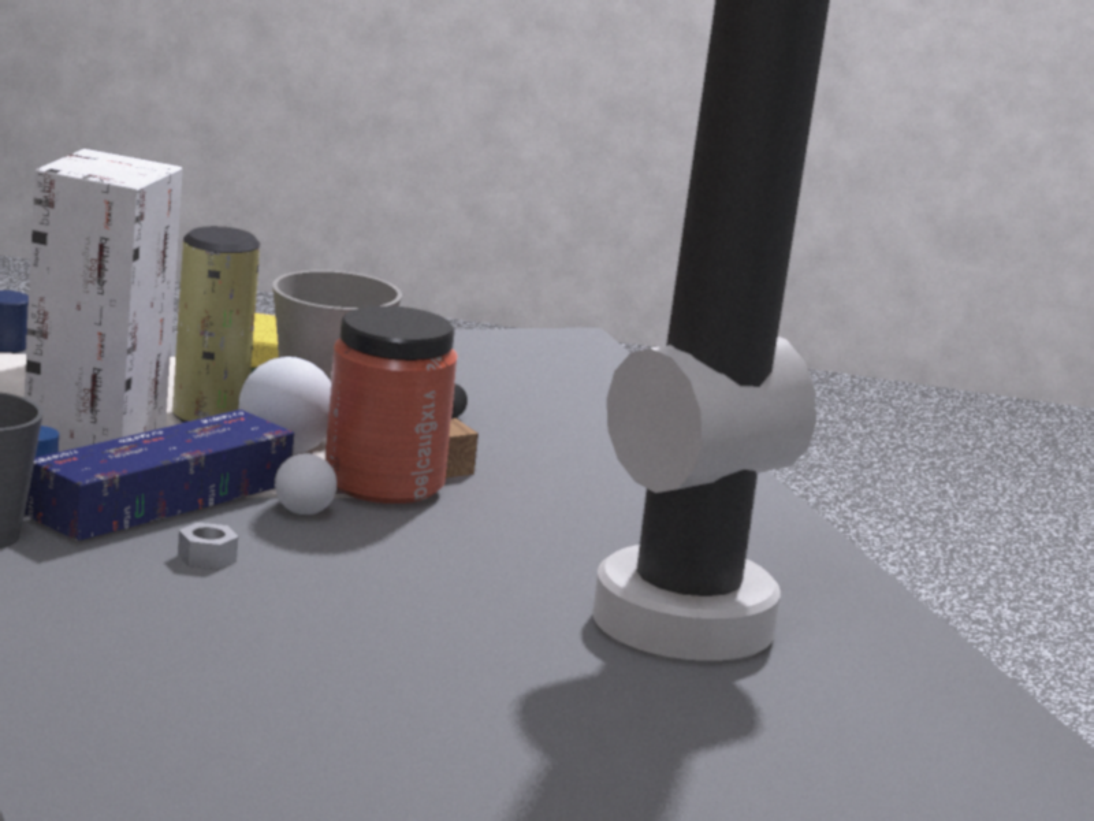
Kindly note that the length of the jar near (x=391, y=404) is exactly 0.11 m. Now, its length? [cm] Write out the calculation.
True size = 11.0 cm, as given
Answer: 11.0 cm
